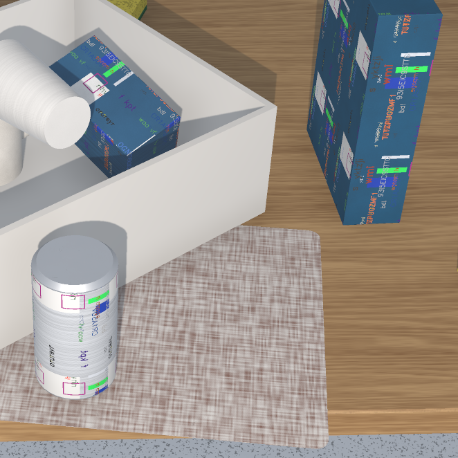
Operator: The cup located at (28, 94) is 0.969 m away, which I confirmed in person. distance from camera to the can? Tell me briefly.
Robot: The range from the camera to the can is 0.828 m.
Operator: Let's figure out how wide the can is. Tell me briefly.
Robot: The true width of the can is 0.059 m.
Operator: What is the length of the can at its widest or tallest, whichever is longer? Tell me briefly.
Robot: Along its longest axis, the can measures 0.122 m.
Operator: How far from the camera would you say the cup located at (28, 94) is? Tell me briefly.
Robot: The z-distance from the camera to the cup located at (28, 94) is 0.969 m.
